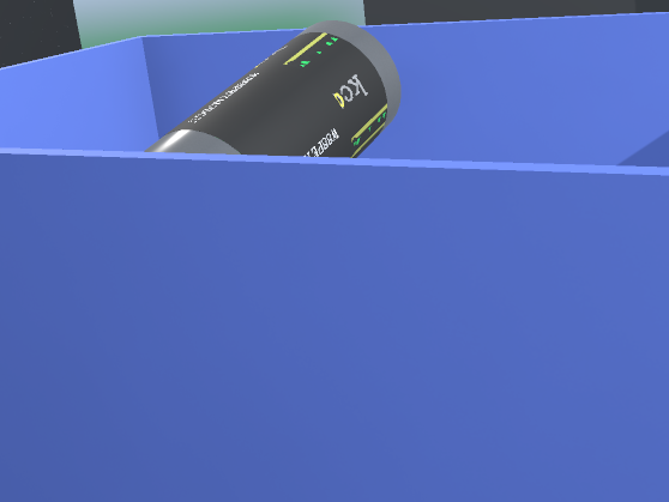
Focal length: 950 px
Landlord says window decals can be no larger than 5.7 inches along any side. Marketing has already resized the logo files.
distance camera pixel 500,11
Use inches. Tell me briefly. 25.4 inches, roughly.
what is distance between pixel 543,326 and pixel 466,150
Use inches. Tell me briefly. 11.1 inches or so.
